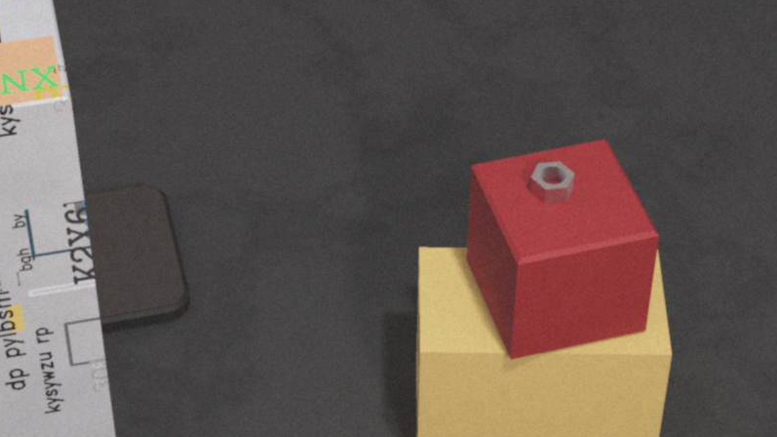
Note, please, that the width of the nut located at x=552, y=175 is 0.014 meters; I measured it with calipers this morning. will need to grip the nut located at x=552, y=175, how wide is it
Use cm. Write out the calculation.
Real size = 1.4 cm, as given
Answer: 1.4 cm
